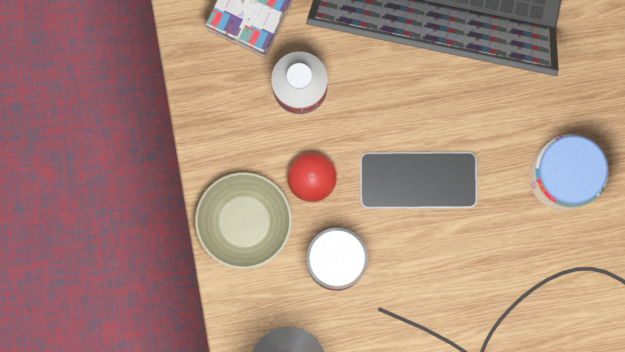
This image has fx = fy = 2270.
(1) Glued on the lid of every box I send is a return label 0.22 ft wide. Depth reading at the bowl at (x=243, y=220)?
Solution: 9.3 ft, roughly.
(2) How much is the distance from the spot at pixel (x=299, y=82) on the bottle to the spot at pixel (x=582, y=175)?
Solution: Around 1.2 ft, point to point.
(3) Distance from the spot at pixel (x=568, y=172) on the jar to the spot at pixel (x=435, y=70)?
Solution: My estimate is 0.8 ft.
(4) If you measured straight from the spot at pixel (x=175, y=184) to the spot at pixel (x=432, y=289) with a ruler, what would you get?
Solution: Approximately 2.5 ft.
